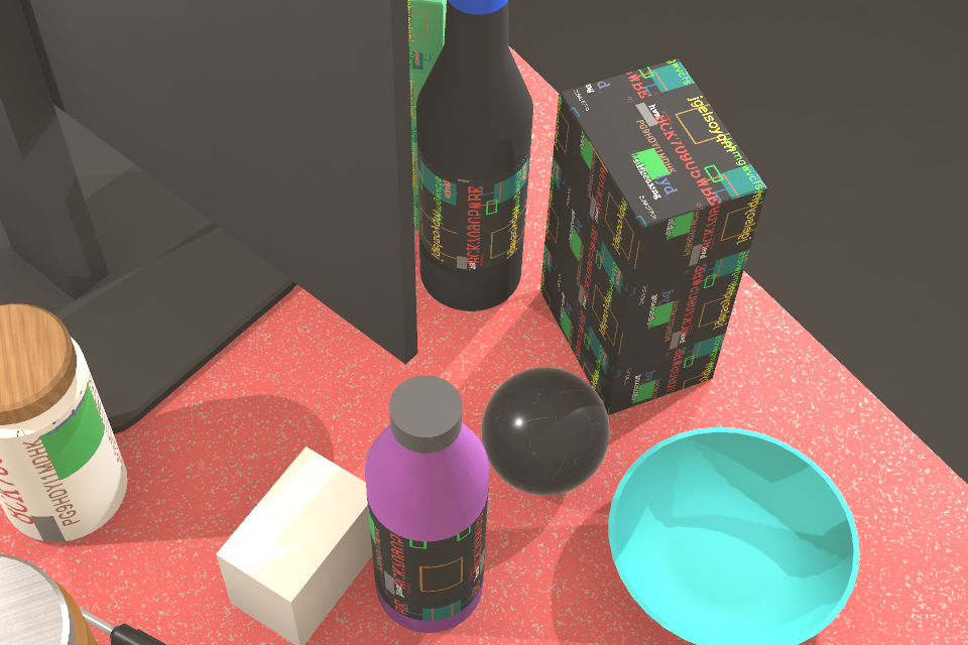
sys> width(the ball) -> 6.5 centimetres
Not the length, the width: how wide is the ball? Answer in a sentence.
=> It's 6.5 centimetres.
